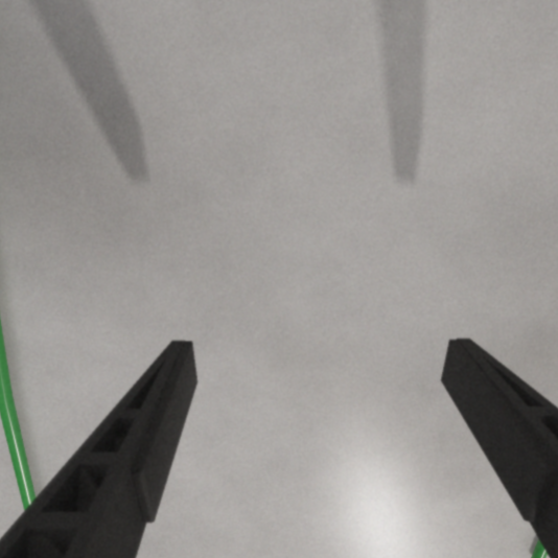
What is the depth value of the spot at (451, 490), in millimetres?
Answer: 164 millimeters
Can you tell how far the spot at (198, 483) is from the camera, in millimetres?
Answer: 164 millimeters
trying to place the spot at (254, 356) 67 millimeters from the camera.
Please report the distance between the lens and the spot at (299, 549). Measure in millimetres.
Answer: 183 millimeters
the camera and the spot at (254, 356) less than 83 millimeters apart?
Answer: no
